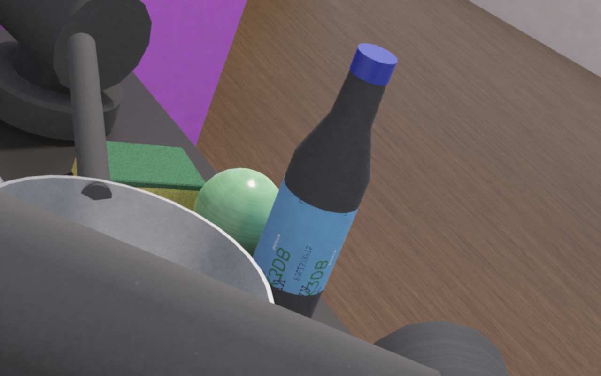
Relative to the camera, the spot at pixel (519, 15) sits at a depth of 4.281 meters.
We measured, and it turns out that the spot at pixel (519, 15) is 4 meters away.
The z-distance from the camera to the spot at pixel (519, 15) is 4 meters.
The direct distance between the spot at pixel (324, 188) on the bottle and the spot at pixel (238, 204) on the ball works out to 0.103 meters.
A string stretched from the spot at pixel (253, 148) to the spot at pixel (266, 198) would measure 1.708 meters.
